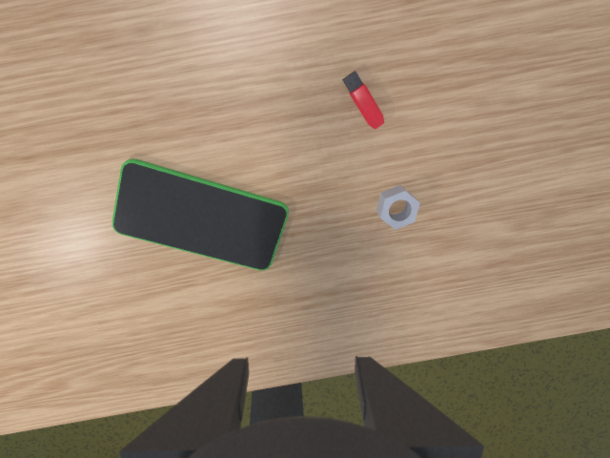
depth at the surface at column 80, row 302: 39.4 cm
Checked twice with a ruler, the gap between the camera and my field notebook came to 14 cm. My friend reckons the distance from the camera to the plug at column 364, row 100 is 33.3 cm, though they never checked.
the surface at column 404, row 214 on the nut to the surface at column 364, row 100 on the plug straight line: 10.9 cm
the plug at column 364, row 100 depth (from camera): 32.5 cm
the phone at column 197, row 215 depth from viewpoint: 35.7 cm
